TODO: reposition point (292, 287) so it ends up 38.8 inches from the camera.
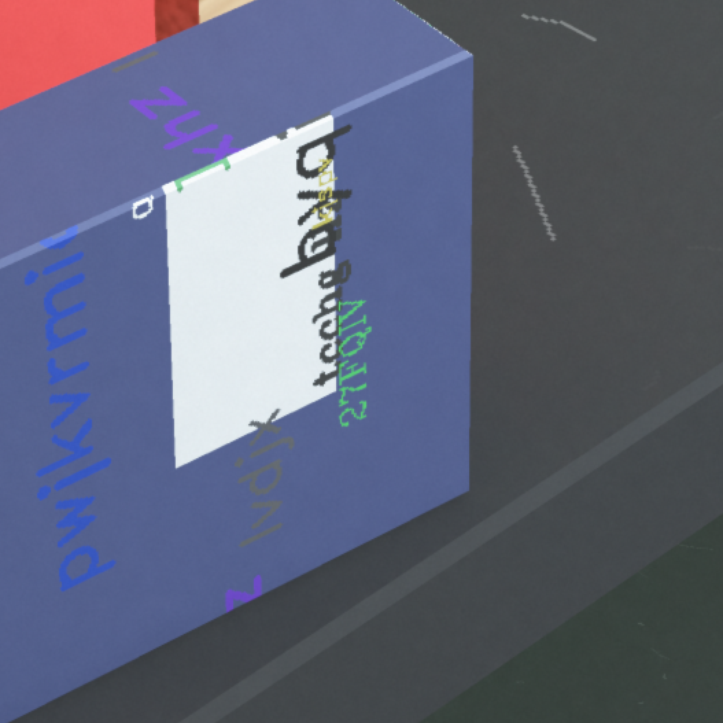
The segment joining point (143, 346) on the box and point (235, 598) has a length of 2.1 inches.
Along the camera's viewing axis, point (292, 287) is 27 inches out.
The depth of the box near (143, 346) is 26.4 inches.
